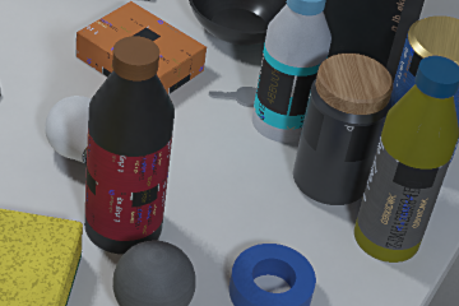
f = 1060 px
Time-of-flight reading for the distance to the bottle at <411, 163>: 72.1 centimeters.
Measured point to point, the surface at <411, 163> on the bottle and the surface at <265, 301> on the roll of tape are 13.6 centimeters apart.
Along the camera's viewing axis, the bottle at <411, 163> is 72.1 centimeters out.
